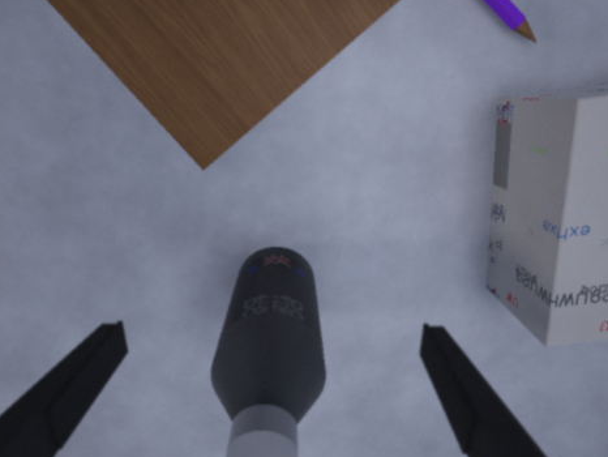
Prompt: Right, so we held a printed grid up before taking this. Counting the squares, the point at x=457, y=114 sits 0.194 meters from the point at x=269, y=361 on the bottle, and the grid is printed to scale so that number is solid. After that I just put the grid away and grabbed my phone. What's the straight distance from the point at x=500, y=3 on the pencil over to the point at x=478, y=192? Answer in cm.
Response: 11.6

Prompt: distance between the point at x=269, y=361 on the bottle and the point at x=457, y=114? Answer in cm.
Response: 19.4

